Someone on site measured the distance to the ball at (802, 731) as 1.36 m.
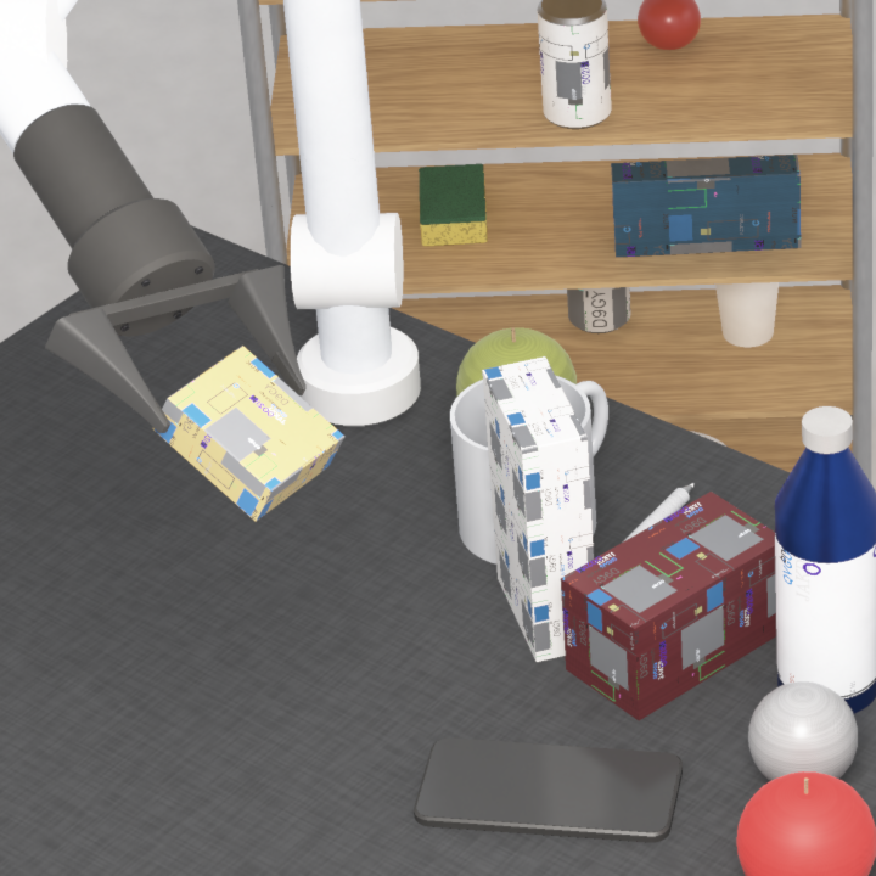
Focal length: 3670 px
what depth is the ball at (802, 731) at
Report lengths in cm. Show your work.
Depth = 136.0 cm (from the question)
There's nothing to calculate: the depth is 136.0 cm.
